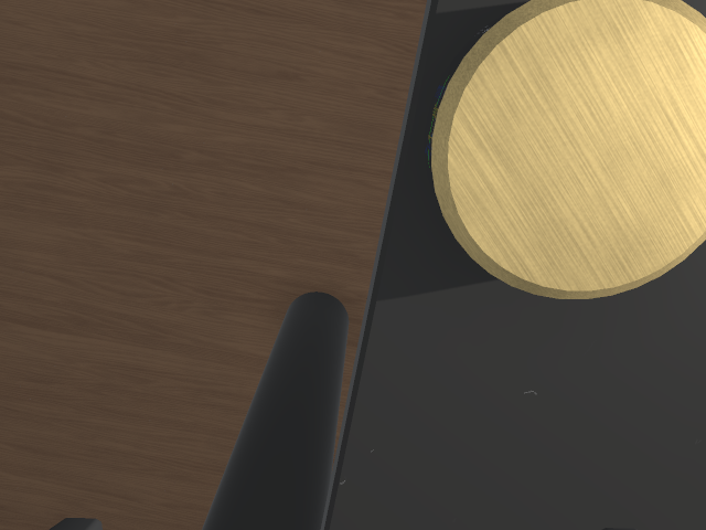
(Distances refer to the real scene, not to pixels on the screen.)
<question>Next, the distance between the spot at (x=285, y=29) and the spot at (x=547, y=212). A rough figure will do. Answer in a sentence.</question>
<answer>From the spot at (x=285, y=29) to the spot at (x=547, y=212) it is 66 cm.</answer>
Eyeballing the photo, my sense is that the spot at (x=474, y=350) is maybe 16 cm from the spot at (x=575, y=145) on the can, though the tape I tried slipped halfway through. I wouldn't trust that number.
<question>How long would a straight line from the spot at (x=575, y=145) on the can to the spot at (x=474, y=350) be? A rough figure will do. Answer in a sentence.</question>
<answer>The 3D distance between the spot at (x=575, y=145) on the can and the spot at (x=474, y=350) comes to 8 cm.</answer>
